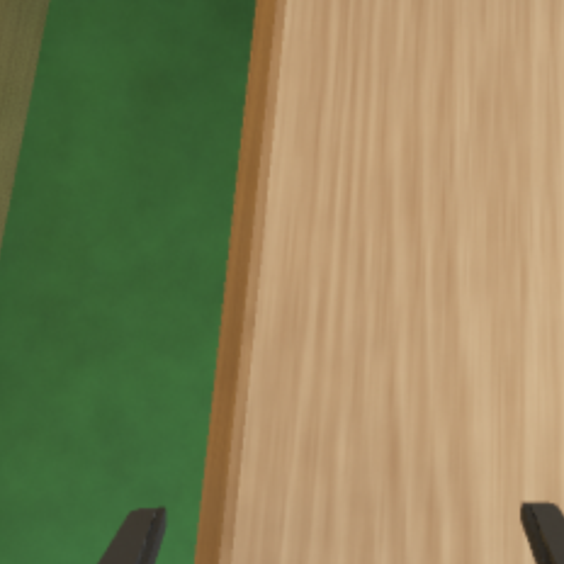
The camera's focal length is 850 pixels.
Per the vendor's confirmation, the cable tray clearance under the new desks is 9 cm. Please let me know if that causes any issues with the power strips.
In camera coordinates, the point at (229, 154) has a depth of 120 cm.
